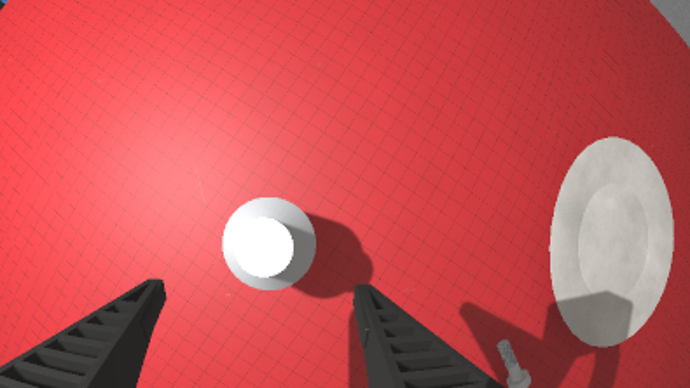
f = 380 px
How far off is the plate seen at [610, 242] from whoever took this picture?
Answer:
It's 34.4 centimetres away.
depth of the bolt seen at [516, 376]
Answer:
Depth: 30.5 centimetres.
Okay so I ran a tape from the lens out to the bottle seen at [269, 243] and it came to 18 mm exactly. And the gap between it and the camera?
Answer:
That 18 mm doesn't fit this picture. I'd estimate 18.4 centimetres.
